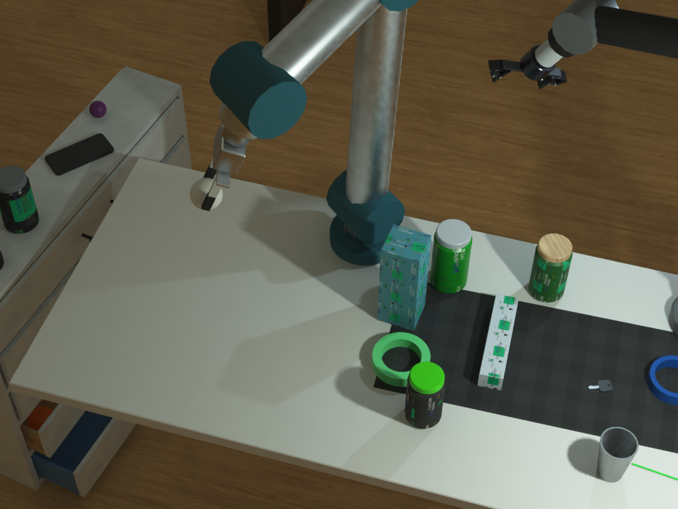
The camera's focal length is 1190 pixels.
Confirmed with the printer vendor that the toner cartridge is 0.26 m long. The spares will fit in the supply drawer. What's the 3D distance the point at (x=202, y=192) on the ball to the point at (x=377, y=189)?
Close to 0.39 m.
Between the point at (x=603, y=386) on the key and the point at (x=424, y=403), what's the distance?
That's roughly 0.36 m.
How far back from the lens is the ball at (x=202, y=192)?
Maybe 2.05 m.
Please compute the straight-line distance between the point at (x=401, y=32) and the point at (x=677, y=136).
Just about 1.92 m.
